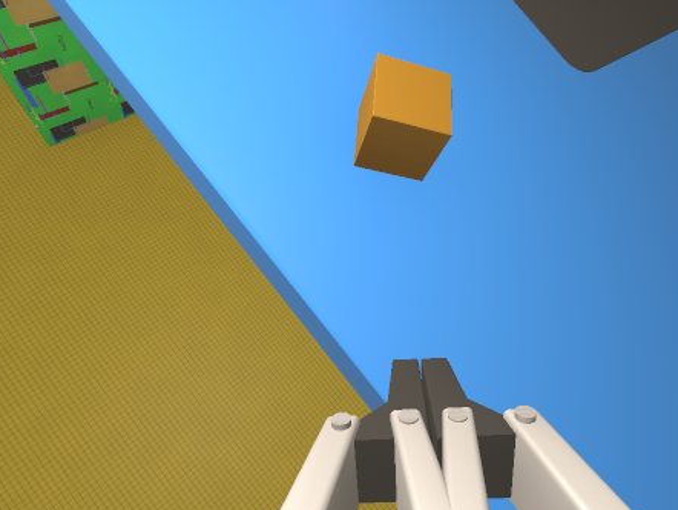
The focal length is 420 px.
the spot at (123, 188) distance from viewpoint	102.5 centimetres
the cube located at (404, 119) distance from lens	17.5 centimetres
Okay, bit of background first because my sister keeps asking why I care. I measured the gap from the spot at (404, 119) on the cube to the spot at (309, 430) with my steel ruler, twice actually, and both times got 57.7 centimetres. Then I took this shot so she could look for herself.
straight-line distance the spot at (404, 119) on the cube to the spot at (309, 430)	57.7 centimetres
